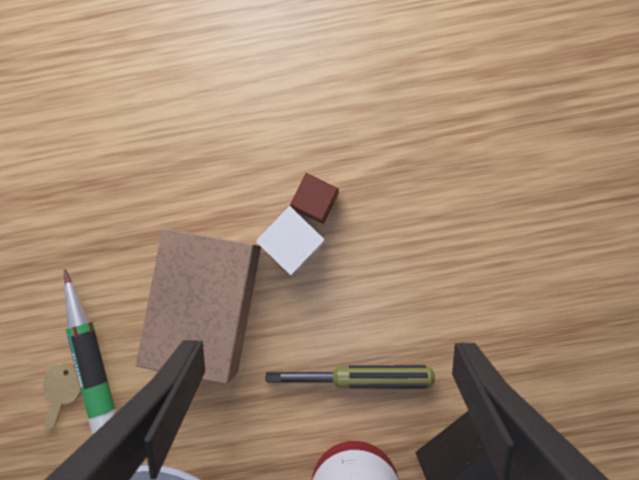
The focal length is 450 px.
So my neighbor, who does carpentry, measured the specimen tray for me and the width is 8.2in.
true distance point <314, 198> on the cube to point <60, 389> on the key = 8.3in
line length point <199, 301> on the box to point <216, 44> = 6.8in
